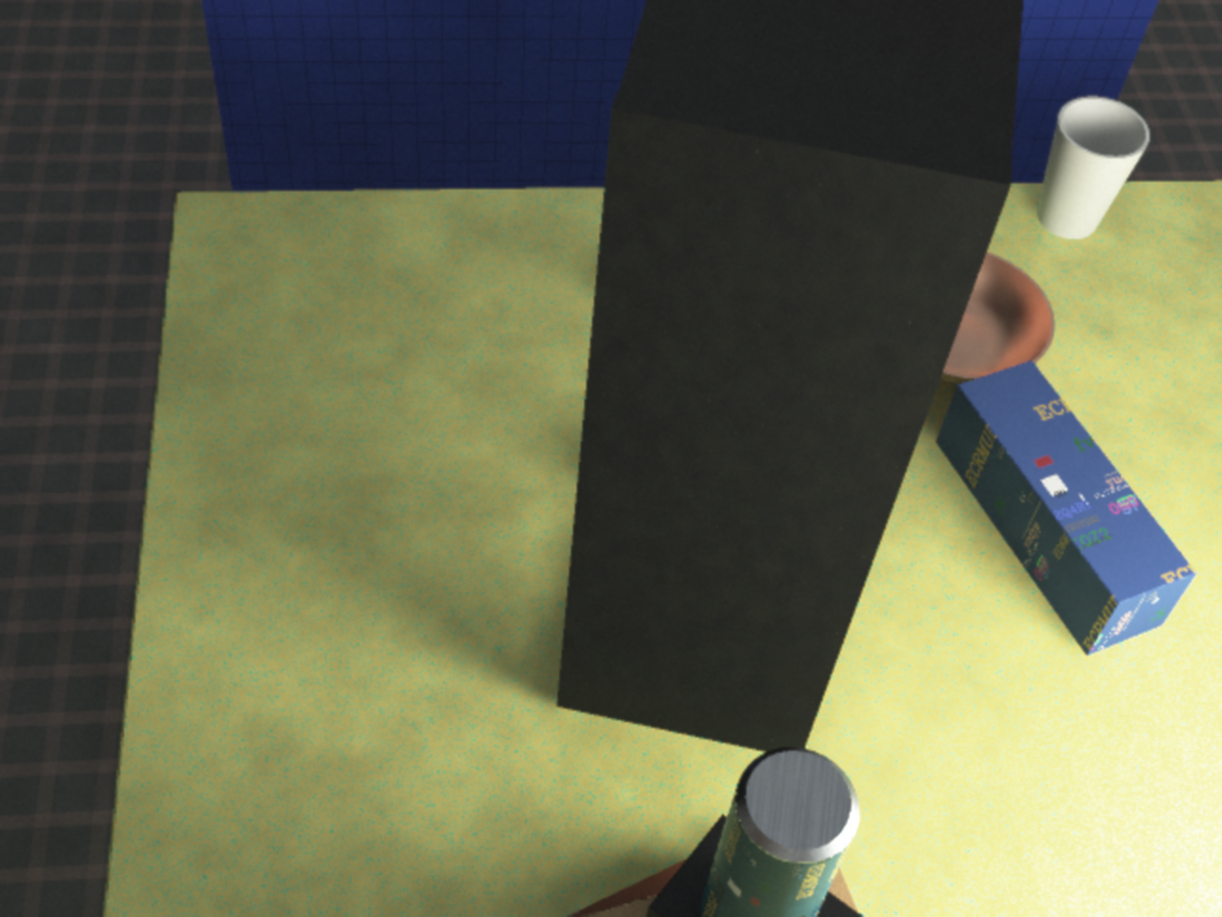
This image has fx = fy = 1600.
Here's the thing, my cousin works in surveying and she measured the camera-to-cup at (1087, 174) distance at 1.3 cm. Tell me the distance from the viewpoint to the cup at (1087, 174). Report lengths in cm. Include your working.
1.3 cm can't be right, so I'll go by the picture.
Real span ≈ 6.4 cm
Endpoints: (1052, 147), (1119, 187)
Apparent span = √((1119 − 1052)² + (187 − 147)²) = 78 px
Distance from the camera = focal length × real span / apparent span = 1600 × 6.4 / 78 = 131.3 cm
